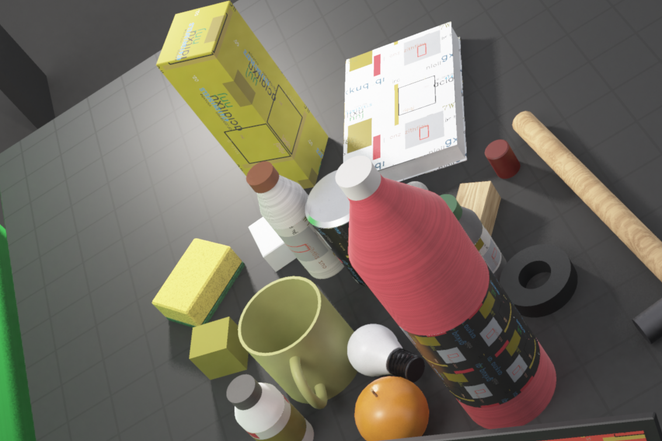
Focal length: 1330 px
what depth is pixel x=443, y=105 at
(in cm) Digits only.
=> 141.7
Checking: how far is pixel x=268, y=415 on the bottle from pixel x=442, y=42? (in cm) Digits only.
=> 50.2
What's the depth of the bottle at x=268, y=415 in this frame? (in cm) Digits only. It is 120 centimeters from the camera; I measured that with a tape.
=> 120
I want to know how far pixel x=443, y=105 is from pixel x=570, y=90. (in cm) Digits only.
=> 13.3
